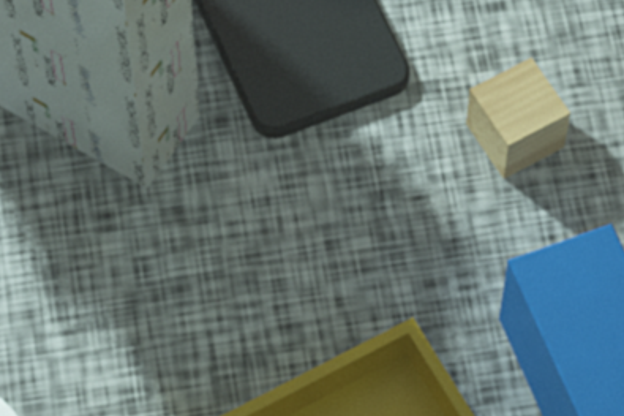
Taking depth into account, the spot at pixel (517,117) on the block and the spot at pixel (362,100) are 6.9 centimeters apart.
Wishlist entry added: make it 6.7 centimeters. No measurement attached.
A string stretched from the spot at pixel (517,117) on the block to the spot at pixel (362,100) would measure 6.9 centimeters.
